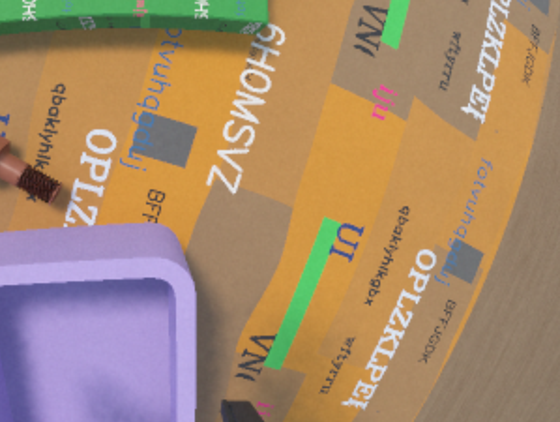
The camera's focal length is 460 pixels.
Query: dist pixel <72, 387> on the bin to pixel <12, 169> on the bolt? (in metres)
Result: 0.113 m
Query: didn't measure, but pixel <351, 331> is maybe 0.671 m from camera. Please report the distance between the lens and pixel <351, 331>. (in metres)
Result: 0.241 m
